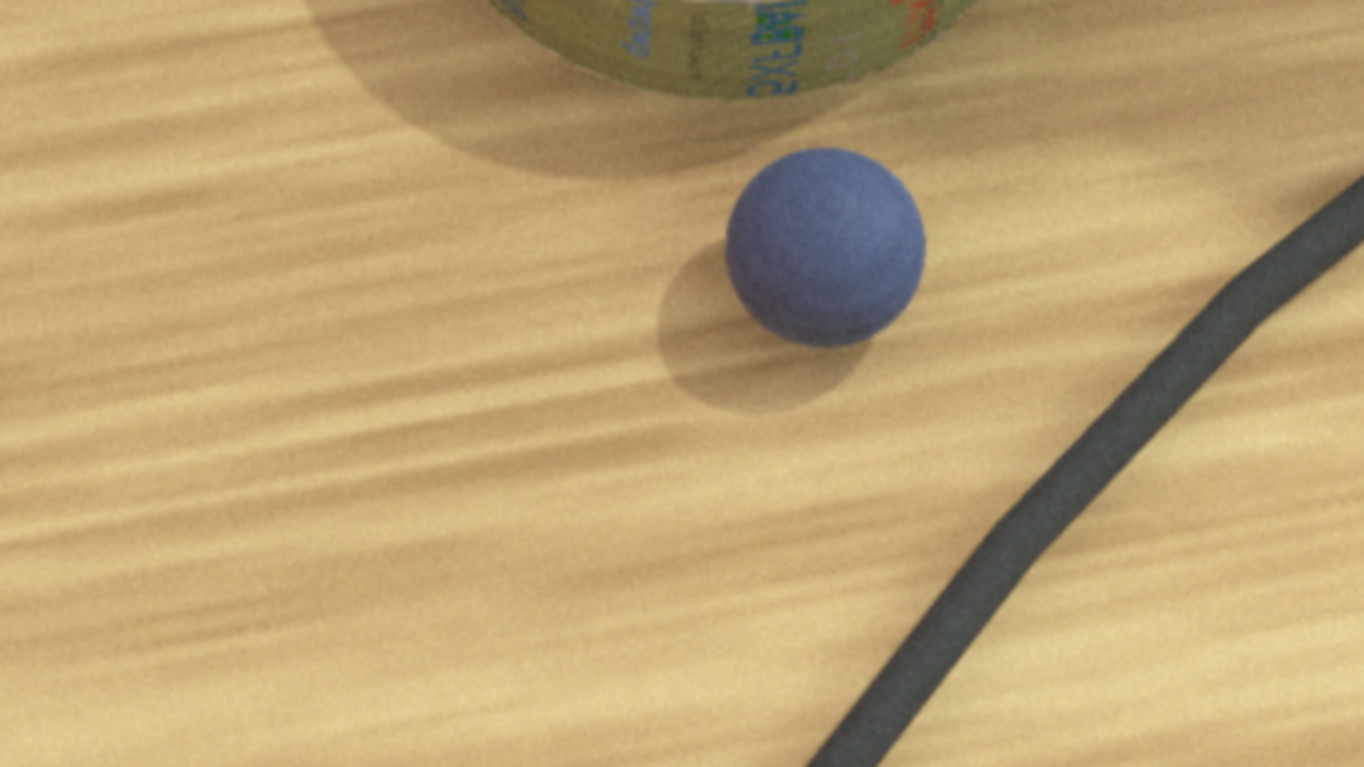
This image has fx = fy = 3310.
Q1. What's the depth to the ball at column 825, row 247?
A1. Somewhere near 39.8 centimeters.

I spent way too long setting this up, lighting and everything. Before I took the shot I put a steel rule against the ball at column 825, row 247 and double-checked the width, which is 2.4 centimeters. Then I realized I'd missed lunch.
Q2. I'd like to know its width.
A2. You said it's 2.4 centimeters.

